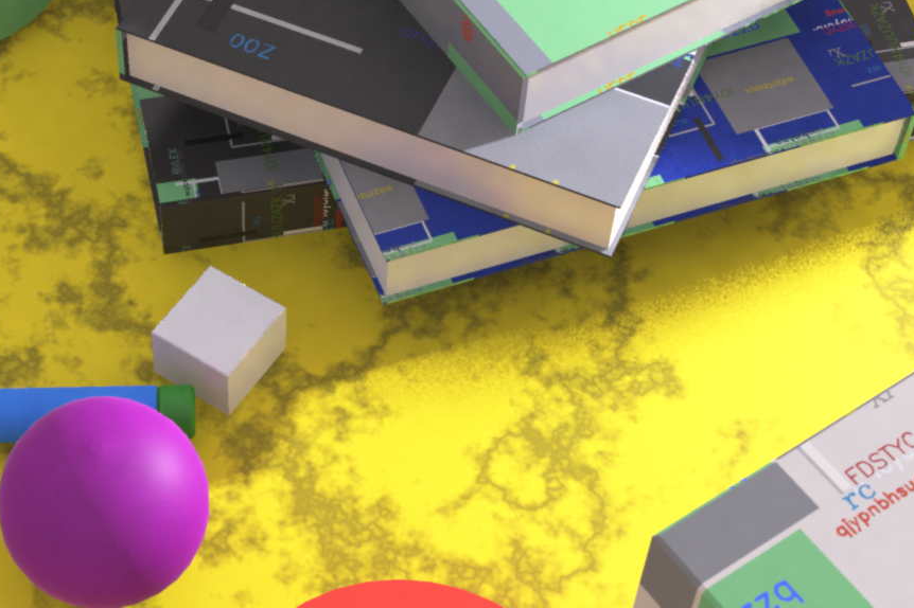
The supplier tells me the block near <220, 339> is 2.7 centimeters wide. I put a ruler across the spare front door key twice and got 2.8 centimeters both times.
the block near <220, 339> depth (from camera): 50.3 centimeters.
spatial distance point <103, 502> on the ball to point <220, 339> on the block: 6.7 centimeters.
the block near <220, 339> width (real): 2.7 centimeters.
